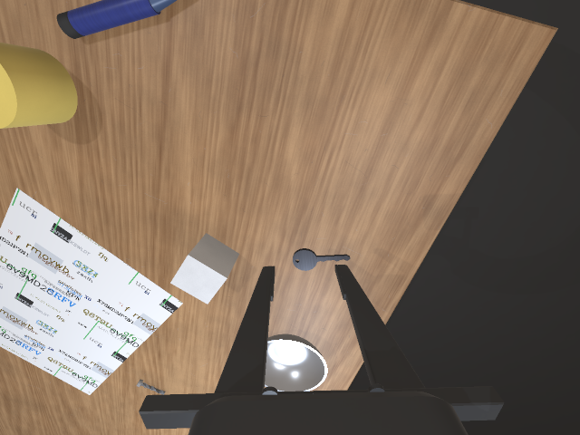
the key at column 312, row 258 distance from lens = 26.2 cm
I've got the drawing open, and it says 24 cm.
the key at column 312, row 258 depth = 24 cm
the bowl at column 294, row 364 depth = 30.5 cm
